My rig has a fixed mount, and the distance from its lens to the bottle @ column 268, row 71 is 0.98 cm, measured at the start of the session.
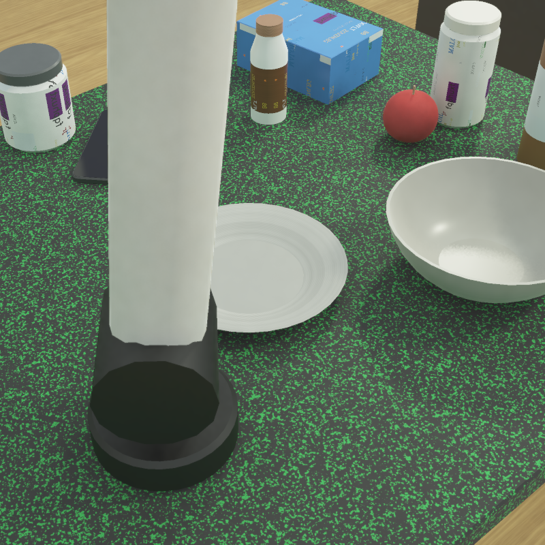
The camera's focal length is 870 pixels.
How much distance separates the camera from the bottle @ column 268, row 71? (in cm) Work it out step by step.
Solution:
0.98 cm can't be right, so I'll go by the picture.
Actual size ≈ 4.0 cm
Edge pixels: (251, 69), (287, 69)
Size in the image = 287 - 251 = 36 px
Distance from the camera = focal length * actual size / size in the image = 870 * 4.0 / 36 = 96.7 cm
